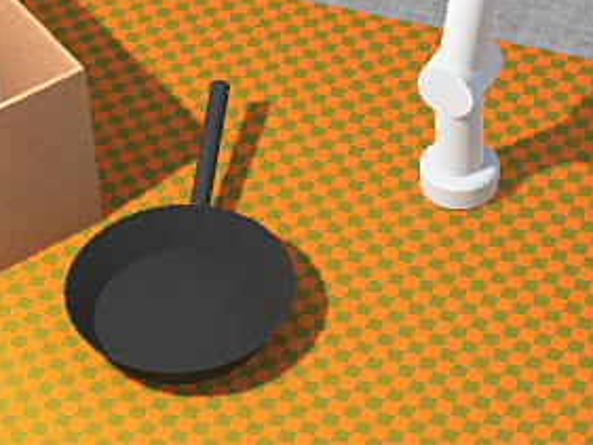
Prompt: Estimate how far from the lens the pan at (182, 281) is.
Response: In camera coordinates, the pan at (182, 281) has a depth of 287 cm.

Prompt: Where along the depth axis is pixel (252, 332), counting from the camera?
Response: Relative to the camera, pixel (252, 332) sits at a depth of 281 cm.

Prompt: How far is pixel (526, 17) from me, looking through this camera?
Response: The distance between the lens and pixel (526, 17) is 436 cm.

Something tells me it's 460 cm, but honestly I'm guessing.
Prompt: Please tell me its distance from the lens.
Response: The depth of pixel (526, 17) is 436 cm.

